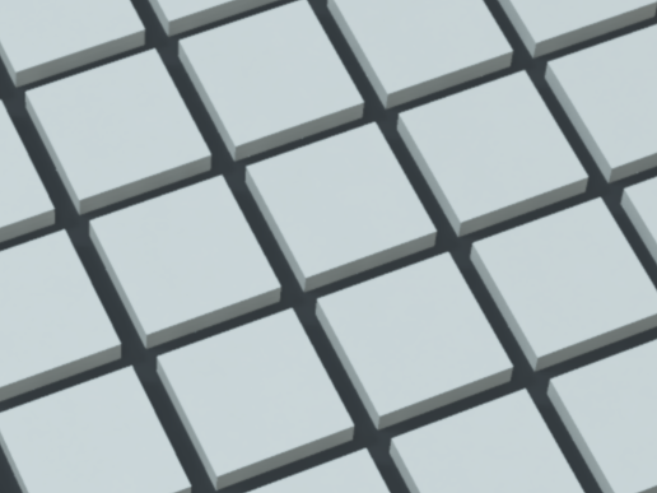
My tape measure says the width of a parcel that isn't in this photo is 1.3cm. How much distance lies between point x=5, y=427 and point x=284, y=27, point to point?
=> 6.2cm
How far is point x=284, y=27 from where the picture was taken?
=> 39cm
